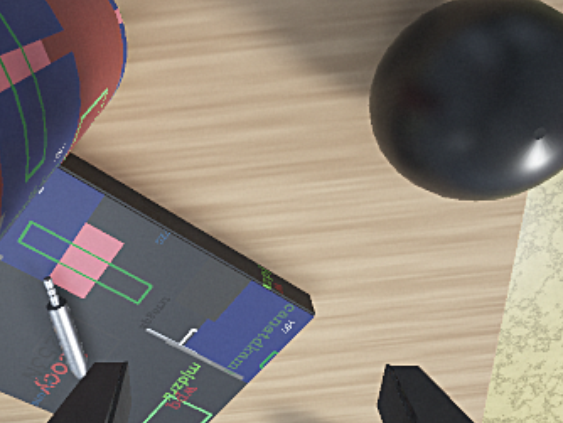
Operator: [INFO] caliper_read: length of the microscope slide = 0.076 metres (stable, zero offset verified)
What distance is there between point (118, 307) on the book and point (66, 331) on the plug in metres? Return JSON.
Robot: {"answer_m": 0.024}
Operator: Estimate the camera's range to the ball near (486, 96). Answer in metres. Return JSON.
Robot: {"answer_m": 0.126}
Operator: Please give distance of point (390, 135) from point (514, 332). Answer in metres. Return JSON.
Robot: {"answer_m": 1.48}
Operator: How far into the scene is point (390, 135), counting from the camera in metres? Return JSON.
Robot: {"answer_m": 0.148}
